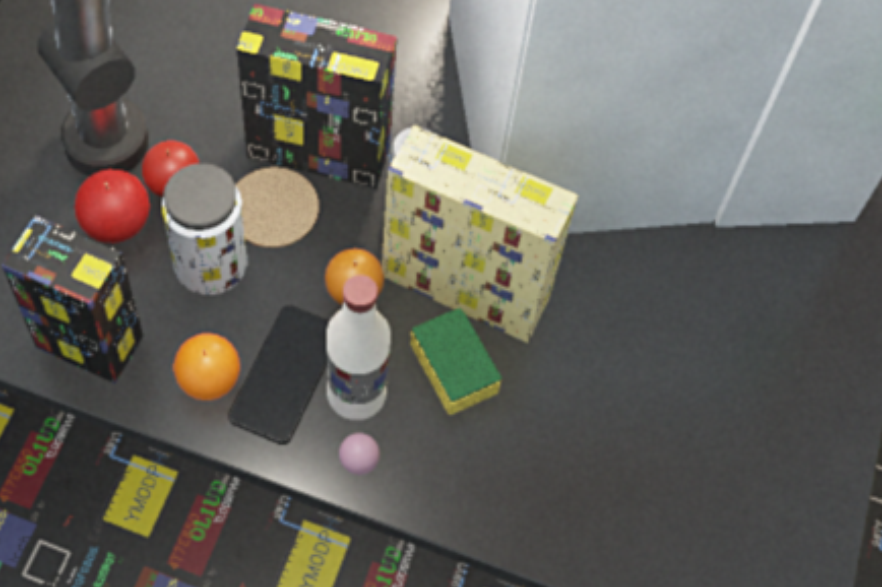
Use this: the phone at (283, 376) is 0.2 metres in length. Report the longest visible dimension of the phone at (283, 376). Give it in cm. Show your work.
True span = 20.0 cm (given)
Answer: 20.0 cm
